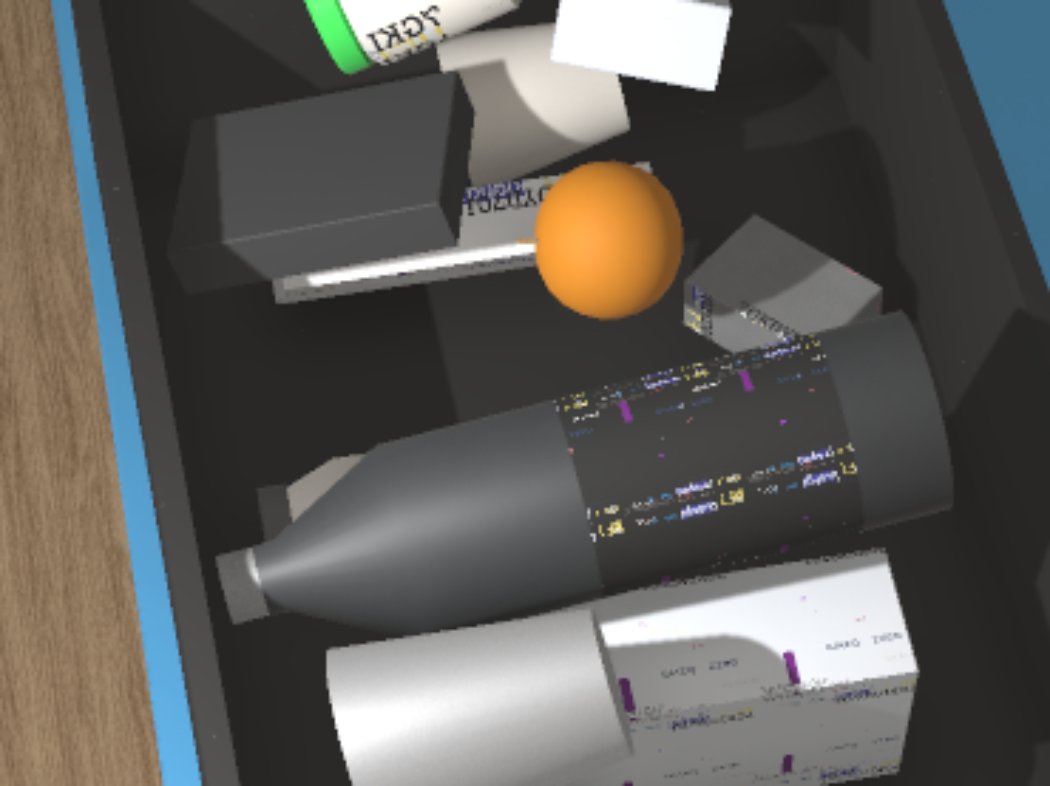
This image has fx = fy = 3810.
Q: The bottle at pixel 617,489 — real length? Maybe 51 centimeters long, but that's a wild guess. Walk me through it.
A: Distance from the camera ≈ 160.8 cm
Endpoints: (226, 589), (938, 406)
Apparent size = √((938 − 226)² + (589 − 406)²) = 735 px
Physical size = distance from the camera × apparent size / focal length = 160.8 × 735 / 3810 = 31.0 cm
